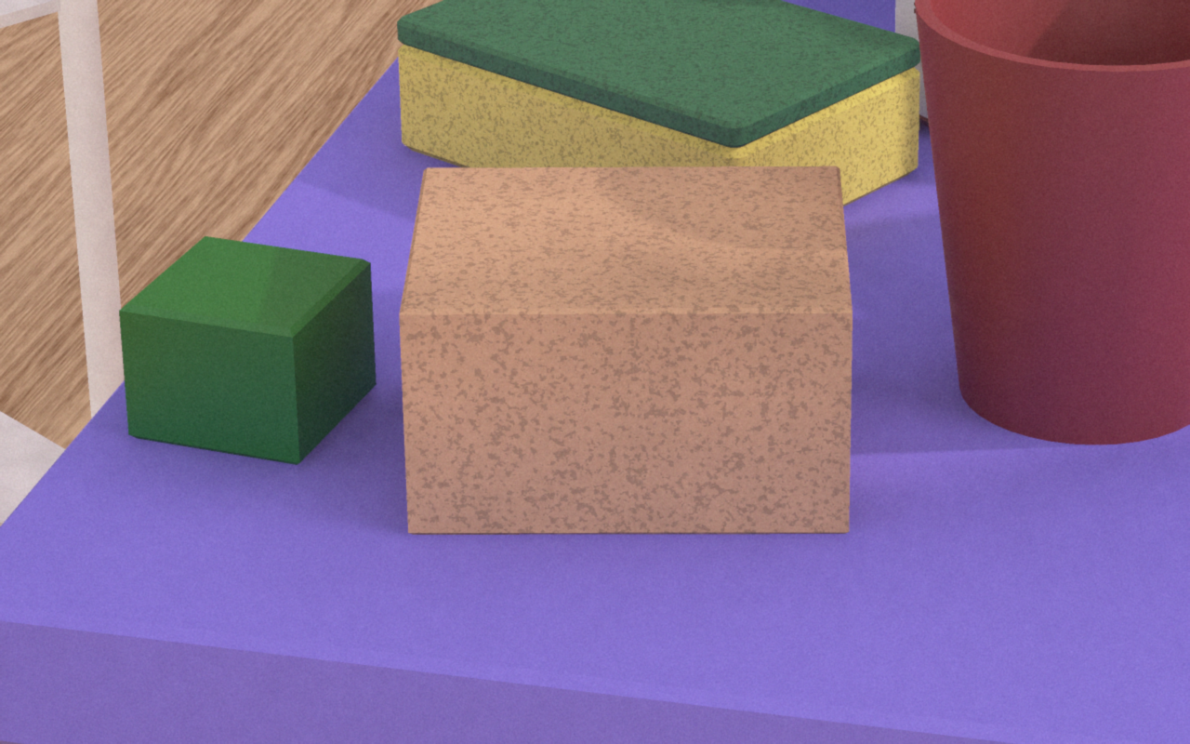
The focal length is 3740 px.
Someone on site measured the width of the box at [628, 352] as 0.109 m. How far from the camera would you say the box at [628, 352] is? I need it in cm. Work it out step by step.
Physical size ~ 10.9 cm (your figure)
Endpoints: (401, 351), (851, 349)
Apparent size = sqrt((851 - 401)**2 + (351 - 349)**2) = 450 px
Depth = focal length * physical size / apparent size = 3740 * 10.9 / 450 = 90.6 cm
